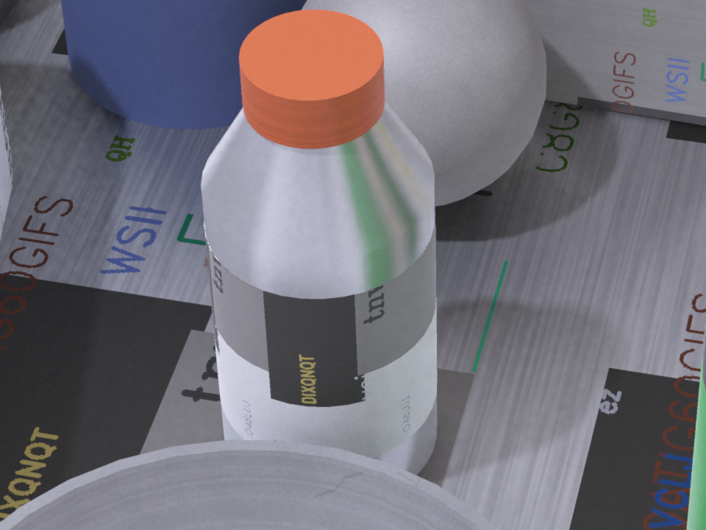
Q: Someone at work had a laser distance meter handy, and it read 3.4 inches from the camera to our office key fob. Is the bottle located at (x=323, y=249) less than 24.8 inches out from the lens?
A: Yes.
